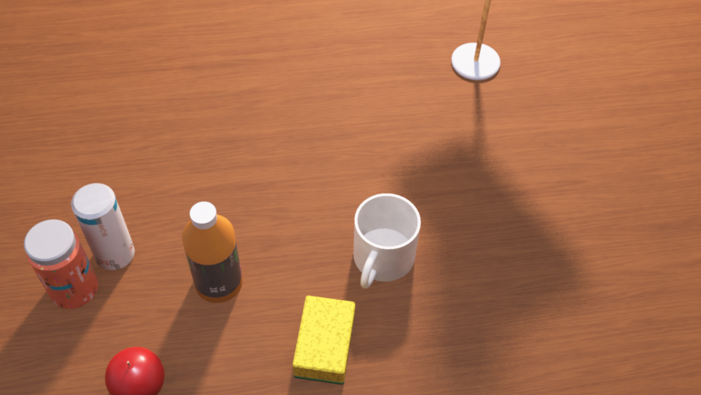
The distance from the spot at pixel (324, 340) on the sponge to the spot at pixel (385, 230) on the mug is 202 mm.
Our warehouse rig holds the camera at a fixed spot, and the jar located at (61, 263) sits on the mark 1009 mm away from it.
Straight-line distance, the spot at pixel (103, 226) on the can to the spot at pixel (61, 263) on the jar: 68 mm.
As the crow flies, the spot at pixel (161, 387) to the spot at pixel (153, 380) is 26 mm.
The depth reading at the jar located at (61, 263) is 1009 mm.
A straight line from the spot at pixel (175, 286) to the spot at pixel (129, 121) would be 299 mm long.
